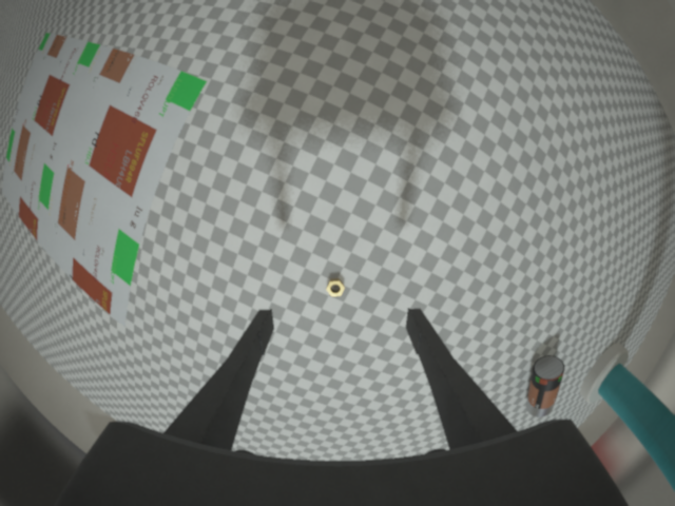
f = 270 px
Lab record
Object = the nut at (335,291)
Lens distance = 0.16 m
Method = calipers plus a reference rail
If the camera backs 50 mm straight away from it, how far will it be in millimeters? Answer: 210
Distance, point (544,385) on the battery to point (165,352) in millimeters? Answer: 327
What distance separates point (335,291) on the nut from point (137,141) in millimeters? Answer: 168
